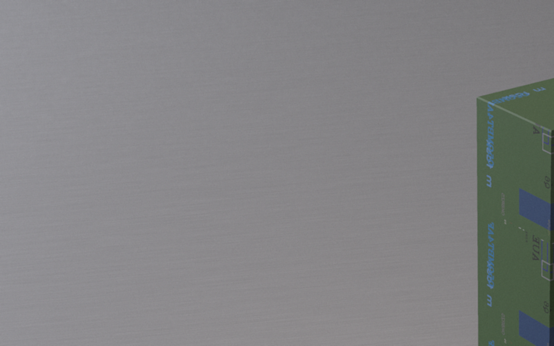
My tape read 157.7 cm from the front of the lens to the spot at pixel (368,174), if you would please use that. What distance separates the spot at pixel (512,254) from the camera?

The camera is 115.6 cm from the spot at pixel (512,254).

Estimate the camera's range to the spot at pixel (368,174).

It's 157.7 cm away.

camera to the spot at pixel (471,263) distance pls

The camera is 141.2 cm from the spot at pixel (471,263).

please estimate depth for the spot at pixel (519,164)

The depth is 112.9 cm.

